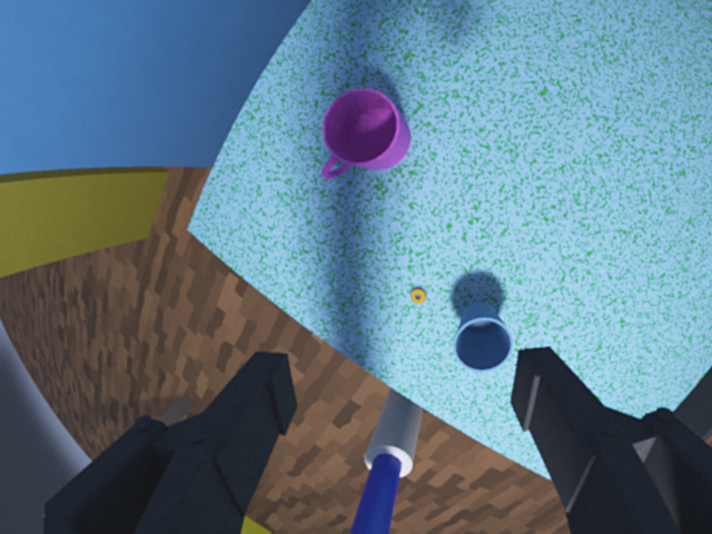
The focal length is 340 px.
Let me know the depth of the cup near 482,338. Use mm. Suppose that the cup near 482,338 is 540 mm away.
540 mm.

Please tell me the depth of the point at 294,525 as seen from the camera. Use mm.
Approximately 2110 mm.

